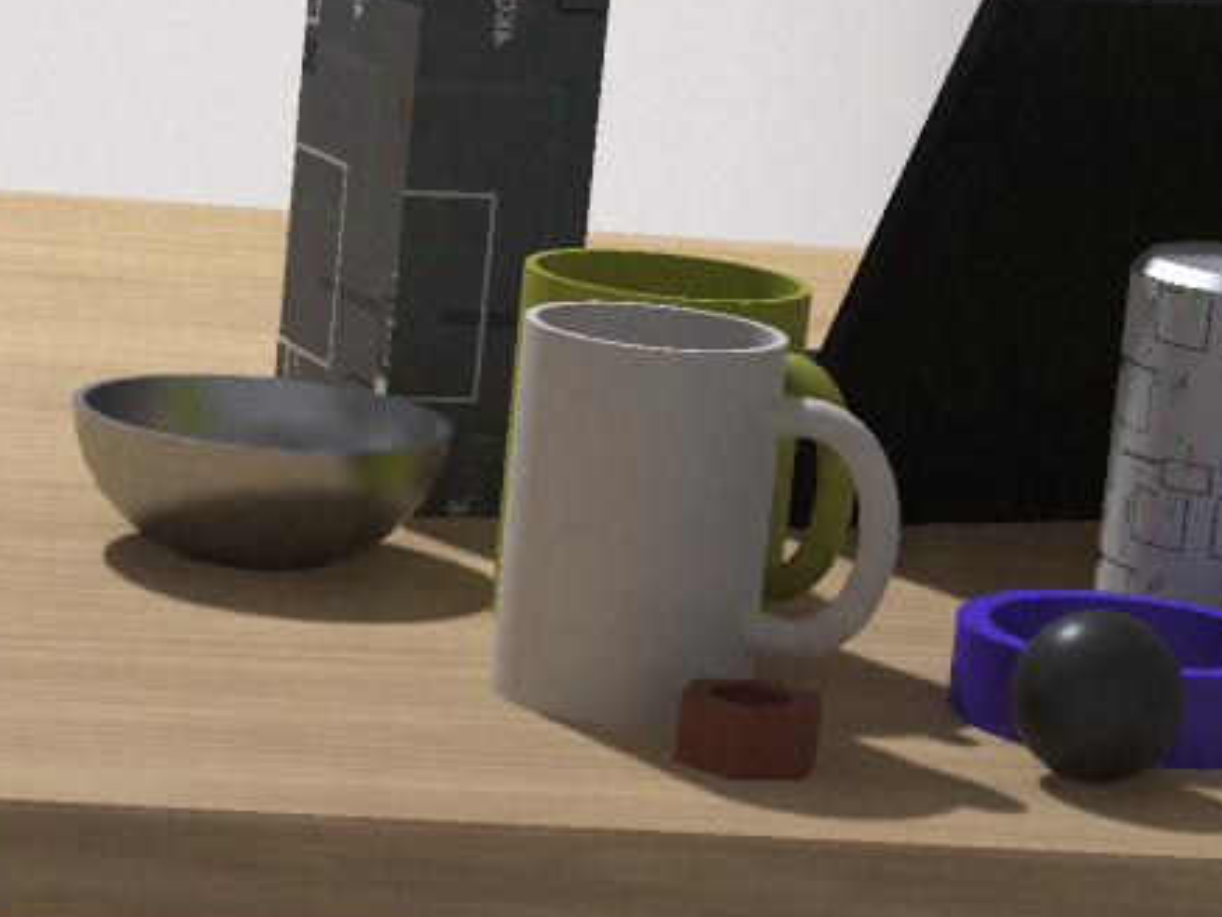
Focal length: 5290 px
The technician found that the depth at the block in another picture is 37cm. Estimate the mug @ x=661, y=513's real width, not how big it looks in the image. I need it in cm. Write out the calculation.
Distance ≈ 131.8 cm
Edges: (506, 502), (896, 540)
Size in the image = √((896 - 506)² + (540 - 502)²) = 392 px
Physical size = distance · size in the image / focal length = 131.8 · 392 / 5290 = 9.8 cm
